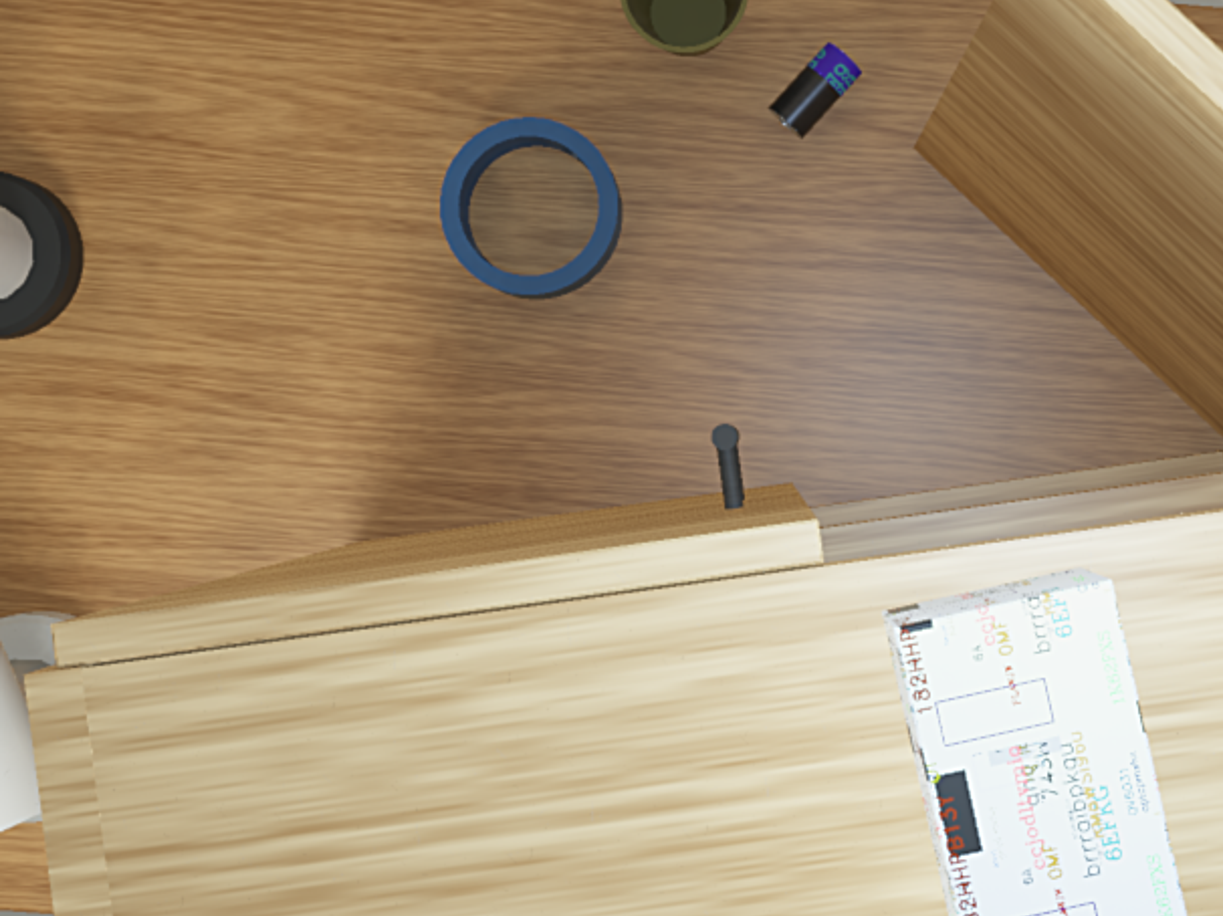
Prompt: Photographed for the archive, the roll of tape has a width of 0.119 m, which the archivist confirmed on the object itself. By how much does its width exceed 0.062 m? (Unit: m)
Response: 0.057 m

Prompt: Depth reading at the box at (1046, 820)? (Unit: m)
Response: about 0.849 m

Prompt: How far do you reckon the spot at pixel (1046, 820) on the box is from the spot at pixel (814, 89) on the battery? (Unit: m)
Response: about 0.857 m

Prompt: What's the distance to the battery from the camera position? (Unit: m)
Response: about 1.633 m

